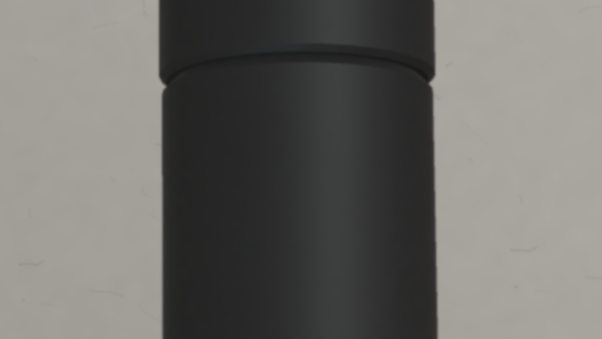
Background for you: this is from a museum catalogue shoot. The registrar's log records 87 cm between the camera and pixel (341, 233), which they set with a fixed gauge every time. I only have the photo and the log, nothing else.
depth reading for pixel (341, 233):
87 cm
